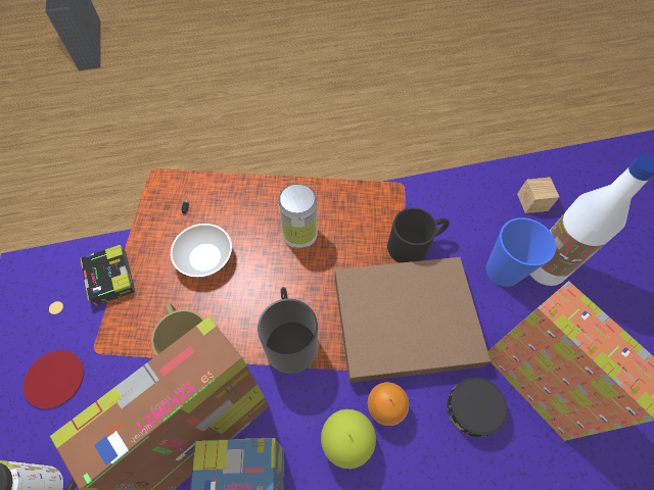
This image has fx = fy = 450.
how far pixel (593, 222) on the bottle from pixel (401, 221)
Approx. 0.307 m.
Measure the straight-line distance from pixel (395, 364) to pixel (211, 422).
Approx. 0.303 m.
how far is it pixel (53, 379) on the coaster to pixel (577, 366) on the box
Approx. 0.777 m.
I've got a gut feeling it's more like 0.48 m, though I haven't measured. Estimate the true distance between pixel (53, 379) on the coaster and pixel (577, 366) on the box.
Approx. 0.777 m.
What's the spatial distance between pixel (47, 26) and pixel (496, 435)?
Approx. 2.517 m.
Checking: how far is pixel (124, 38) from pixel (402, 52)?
Approx. 1.291 m.
